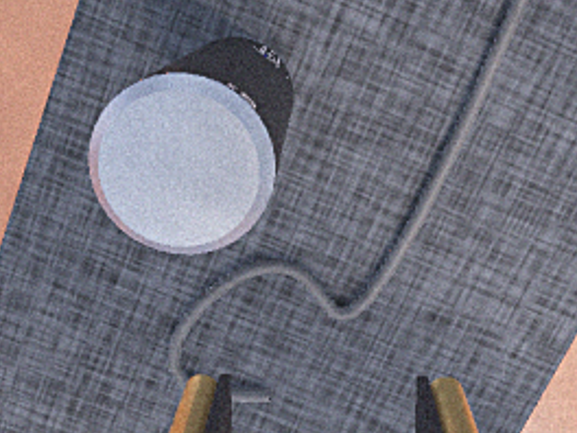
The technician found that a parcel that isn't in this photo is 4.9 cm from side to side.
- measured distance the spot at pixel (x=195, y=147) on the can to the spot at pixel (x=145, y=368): 20.9 cm
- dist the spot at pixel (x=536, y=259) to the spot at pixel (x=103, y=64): 22.7 cm
